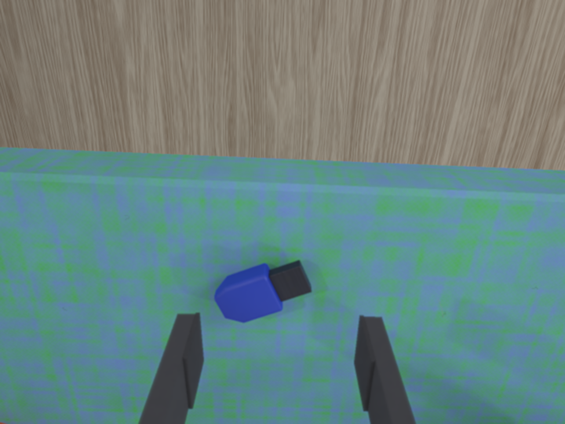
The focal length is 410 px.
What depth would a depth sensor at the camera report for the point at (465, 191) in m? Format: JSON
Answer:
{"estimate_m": 0.141}
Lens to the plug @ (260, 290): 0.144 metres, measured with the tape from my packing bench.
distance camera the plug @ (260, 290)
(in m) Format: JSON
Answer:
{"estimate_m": 0.144}
